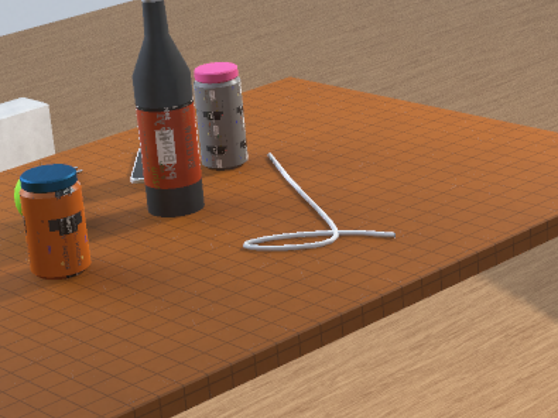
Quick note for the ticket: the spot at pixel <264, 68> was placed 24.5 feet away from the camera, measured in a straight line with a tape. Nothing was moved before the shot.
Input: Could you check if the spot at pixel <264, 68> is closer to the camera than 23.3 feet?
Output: No
